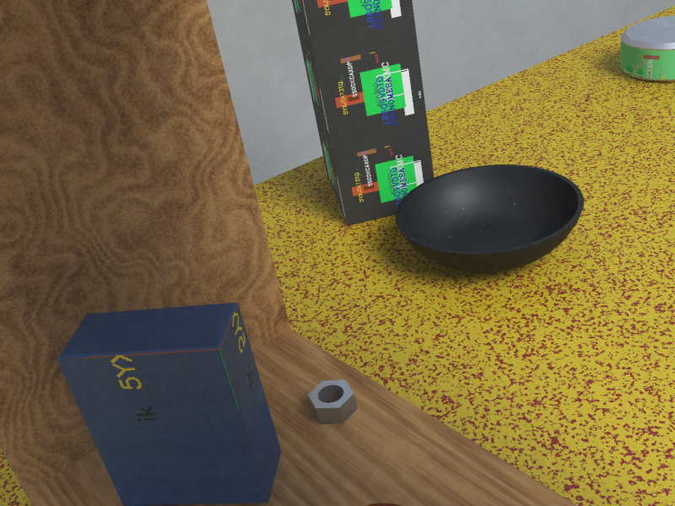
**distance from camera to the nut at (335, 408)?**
0.356 m

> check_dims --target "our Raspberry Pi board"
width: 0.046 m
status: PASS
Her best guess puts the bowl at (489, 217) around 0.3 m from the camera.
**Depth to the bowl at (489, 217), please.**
0.509 m

